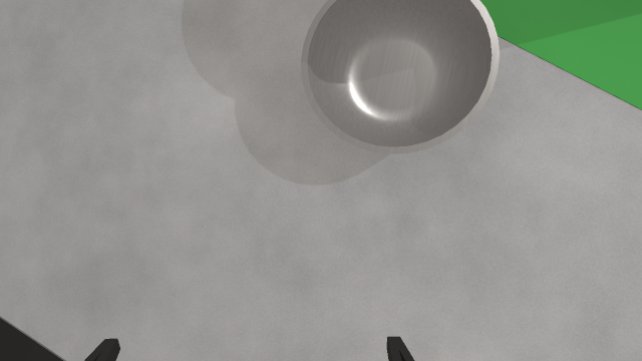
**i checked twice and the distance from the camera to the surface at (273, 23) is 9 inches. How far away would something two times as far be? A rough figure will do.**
18 inches

